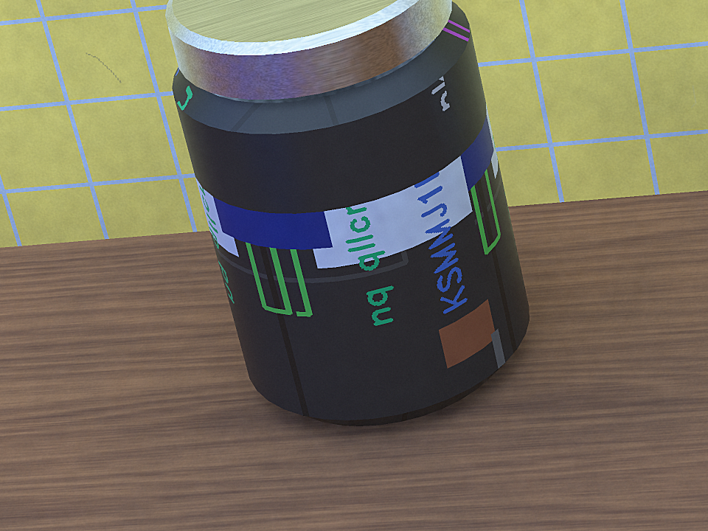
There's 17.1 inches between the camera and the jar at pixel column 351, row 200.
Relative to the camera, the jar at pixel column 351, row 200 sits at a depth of 17.1 inches.
